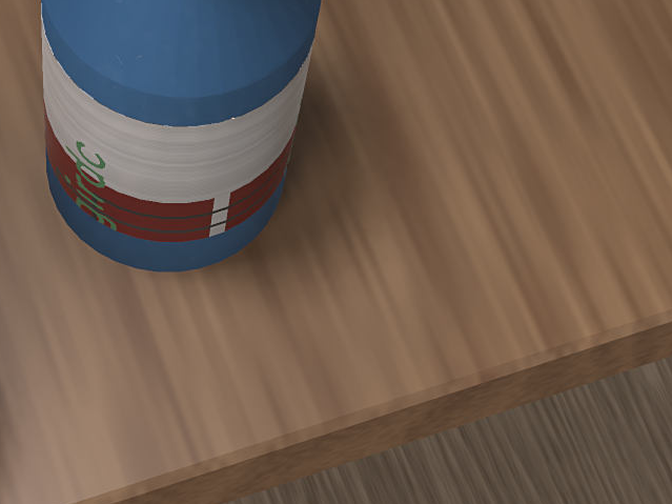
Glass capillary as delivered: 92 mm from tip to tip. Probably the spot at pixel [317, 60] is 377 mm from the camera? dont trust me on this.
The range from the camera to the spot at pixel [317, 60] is 440 mm.
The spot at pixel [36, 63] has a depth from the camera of 432 mm.
